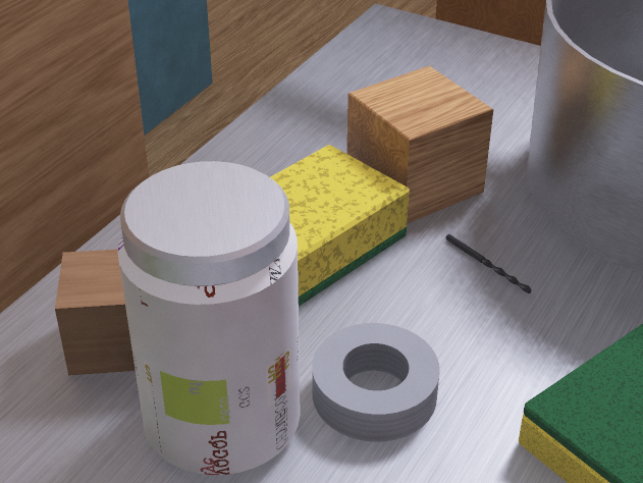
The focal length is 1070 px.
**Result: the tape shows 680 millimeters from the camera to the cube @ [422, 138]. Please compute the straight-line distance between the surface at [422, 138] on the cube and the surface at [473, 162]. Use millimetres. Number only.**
58

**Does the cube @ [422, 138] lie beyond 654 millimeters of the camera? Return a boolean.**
true

